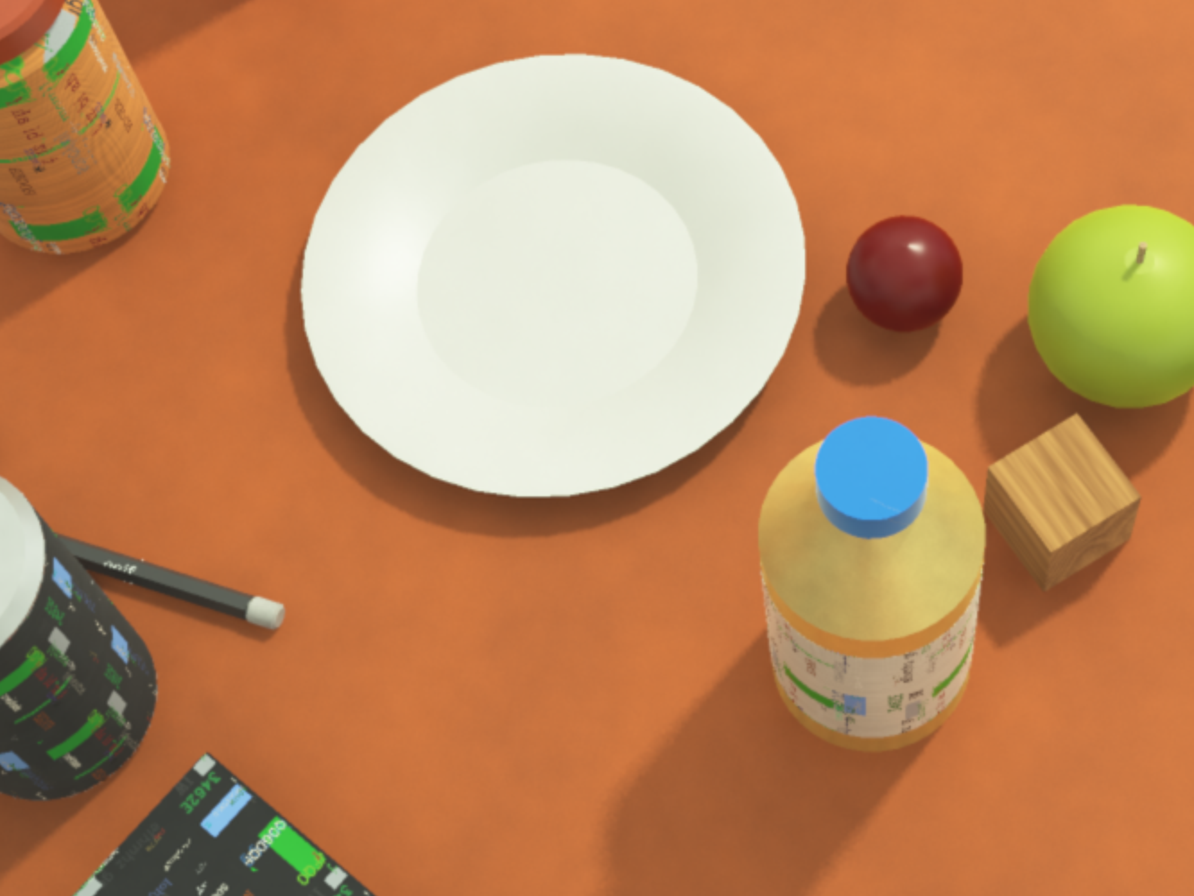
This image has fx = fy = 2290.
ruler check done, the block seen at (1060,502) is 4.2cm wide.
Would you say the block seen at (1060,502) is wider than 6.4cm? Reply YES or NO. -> NO
